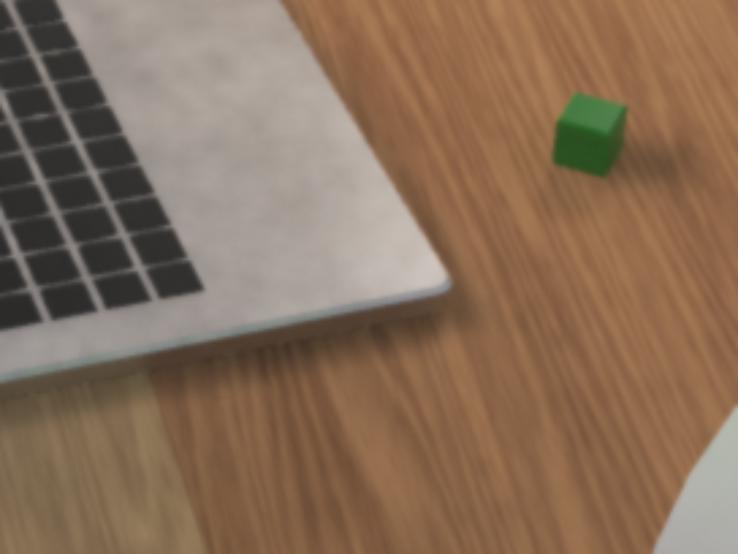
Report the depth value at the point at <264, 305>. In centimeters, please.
around 105.6 centimetres
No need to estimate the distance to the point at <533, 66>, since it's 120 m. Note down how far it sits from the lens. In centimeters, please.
That 120 m doesn't fit this picture. I'd estimate 119.7 centimetres.
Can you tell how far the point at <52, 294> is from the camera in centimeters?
around 105.3 centimetres
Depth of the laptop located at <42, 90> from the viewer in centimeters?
around 114.4 centimetres
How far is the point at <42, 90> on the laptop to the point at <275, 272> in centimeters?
around 13.4 centimetres
